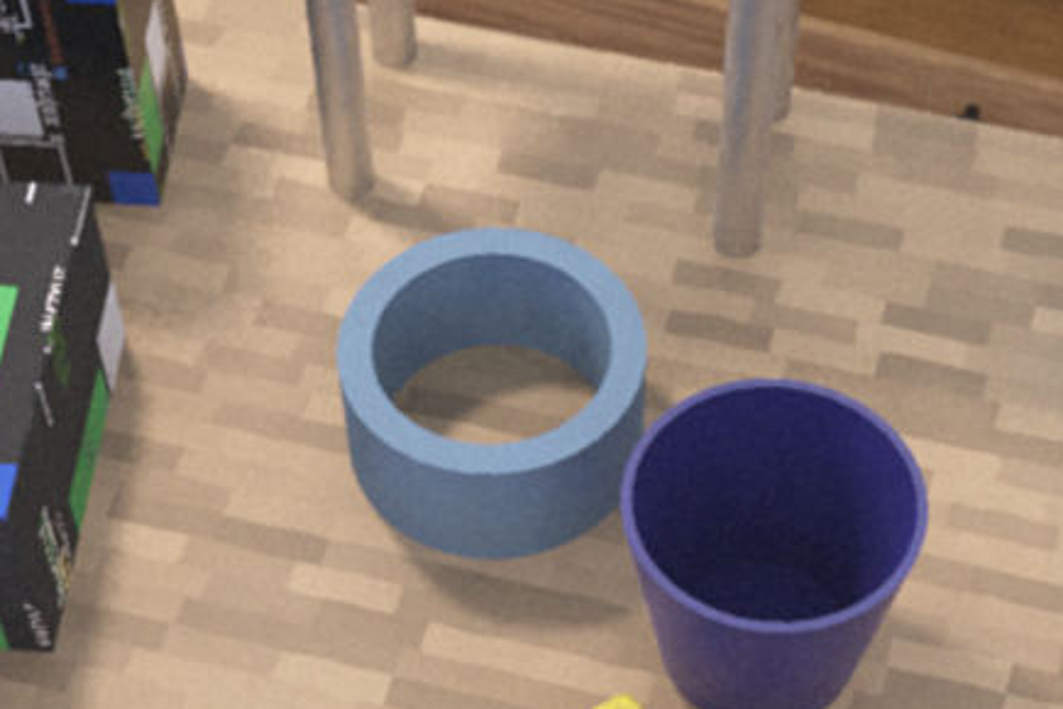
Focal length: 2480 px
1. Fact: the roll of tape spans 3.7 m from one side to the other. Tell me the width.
That 3.7 m doesn't fit this picture. I'd estimate 3.7 inches.
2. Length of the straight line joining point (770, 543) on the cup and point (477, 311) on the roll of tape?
5.1 inches
